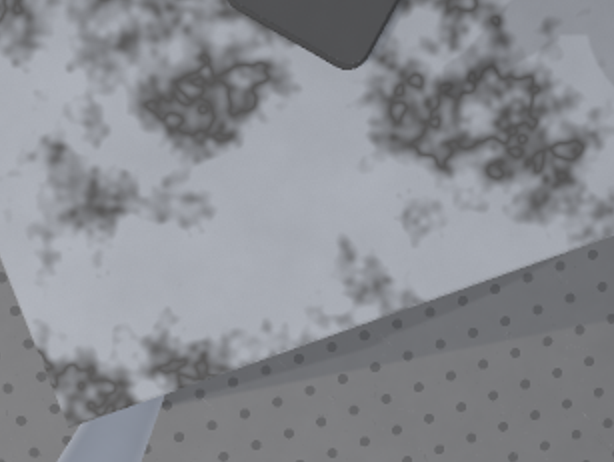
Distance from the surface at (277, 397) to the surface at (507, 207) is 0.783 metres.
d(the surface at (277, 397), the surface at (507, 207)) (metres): 0.783
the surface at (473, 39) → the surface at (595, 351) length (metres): 0.883
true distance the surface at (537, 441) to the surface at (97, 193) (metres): 0.948
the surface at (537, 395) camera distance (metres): 1.082
